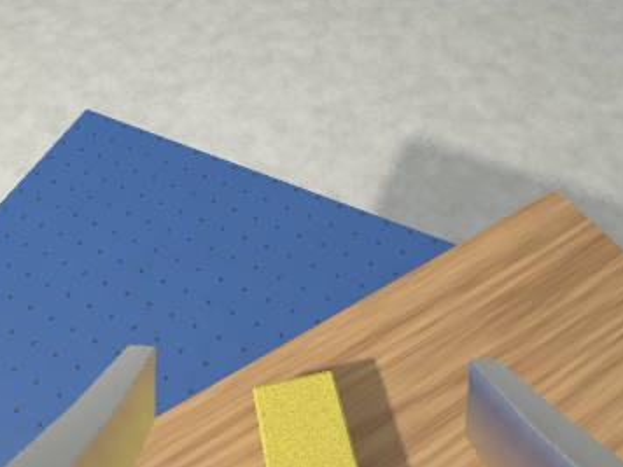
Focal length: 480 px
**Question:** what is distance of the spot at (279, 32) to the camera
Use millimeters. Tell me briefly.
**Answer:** The spot at (279, 32) sits about 1577 mm away.

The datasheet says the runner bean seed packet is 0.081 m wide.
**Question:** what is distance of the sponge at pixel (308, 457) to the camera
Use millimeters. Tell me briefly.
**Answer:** About 334 mm.

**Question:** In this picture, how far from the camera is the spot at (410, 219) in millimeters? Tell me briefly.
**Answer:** About 1244 mm.

